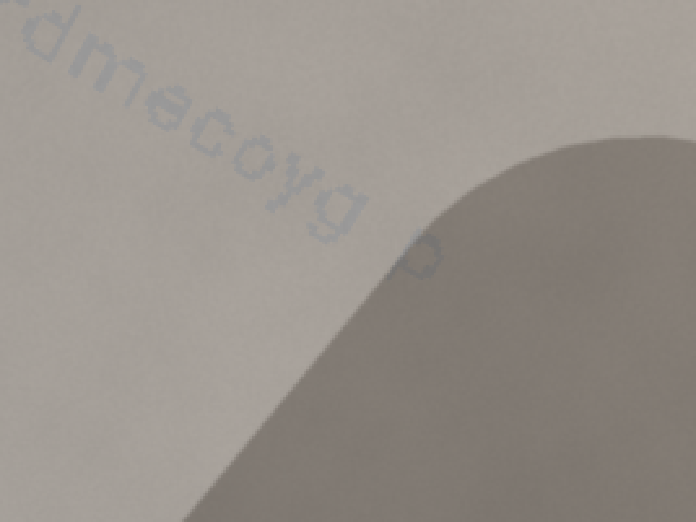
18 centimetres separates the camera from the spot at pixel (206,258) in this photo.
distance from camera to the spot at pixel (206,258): 18 centimetres.
